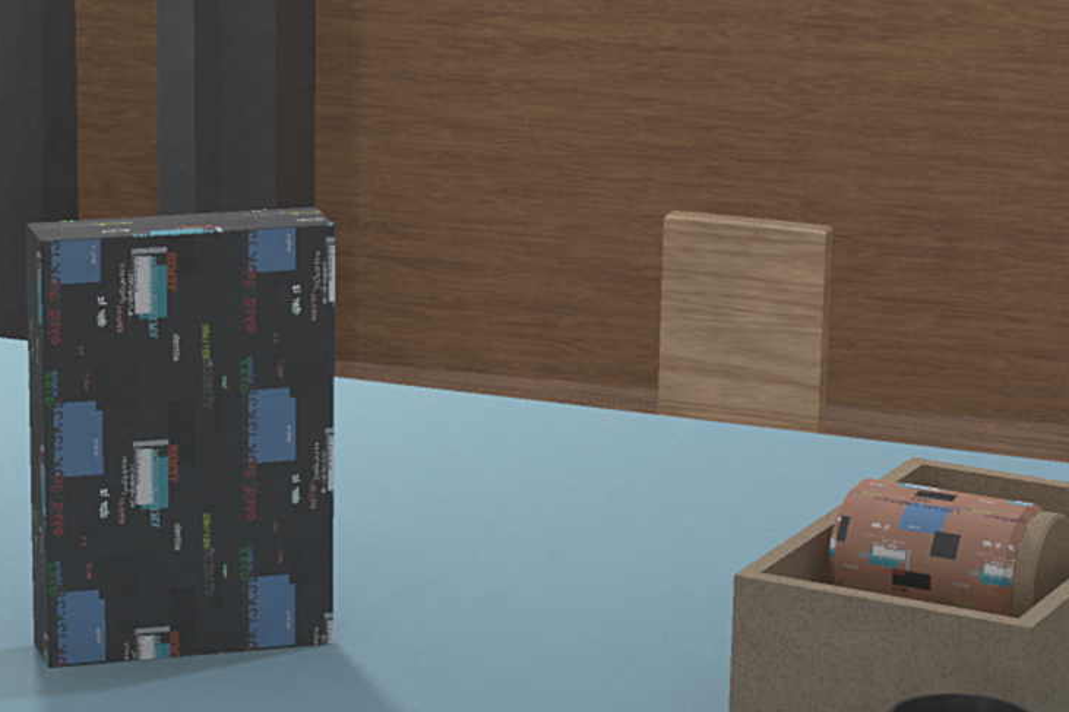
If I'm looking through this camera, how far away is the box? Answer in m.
Around 2.74 m.
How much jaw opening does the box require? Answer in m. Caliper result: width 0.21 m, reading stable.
Using the given value, 0.21 m.
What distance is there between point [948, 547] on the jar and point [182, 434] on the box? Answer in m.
Straight line: 0.53 m.
